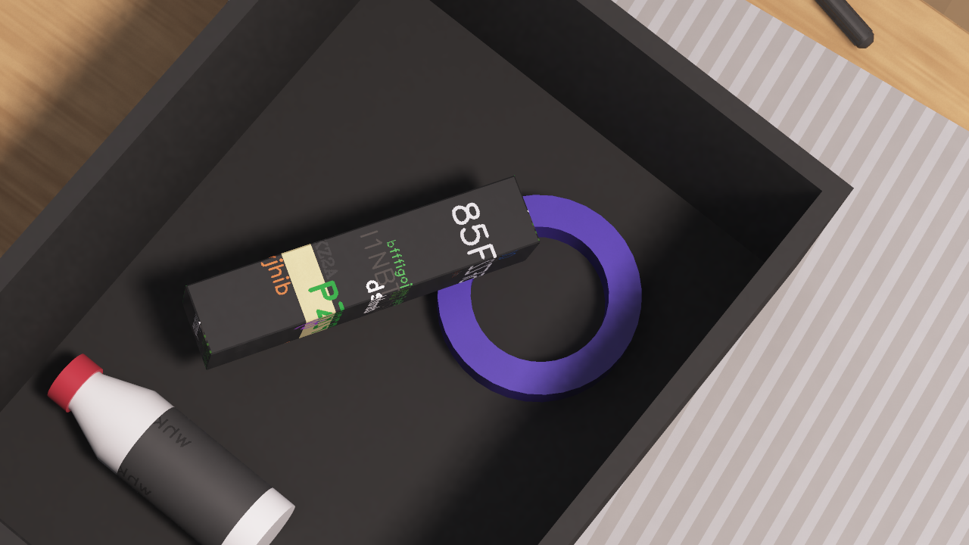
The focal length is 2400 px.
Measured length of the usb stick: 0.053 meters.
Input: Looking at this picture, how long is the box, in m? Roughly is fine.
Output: About 0.2 meters.
